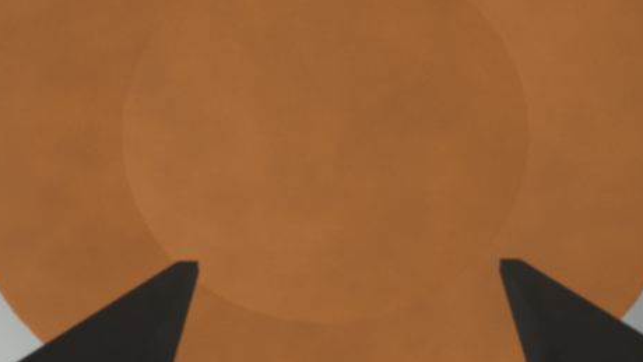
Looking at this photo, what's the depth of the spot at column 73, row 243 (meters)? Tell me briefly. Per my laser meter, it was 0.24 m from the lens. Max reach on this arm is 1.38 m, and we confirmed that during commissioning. The depth is 0.24 m.
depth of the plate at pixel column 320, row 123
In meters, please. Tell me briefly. It's 0.23 m away.
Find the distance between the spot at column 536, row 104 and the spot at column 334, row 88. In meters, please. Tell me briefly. 0.07 m
